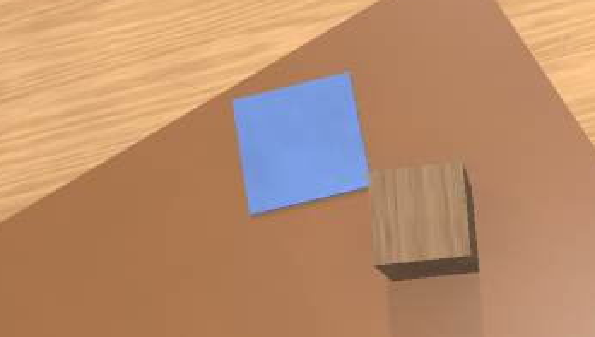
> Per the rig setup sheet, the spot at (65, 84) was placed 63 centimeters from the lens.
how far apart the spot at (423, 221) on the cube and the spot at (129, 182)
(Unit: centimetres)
Roughly 22 centimetres.
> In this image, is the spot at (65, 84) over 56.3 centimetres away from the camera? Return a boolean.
True
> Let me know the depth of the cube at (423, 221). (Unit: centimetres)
Roughly 46.4 centimetres.
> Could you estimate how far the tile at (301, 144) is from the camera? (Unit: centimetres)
Roughly 55.8 centimetres.
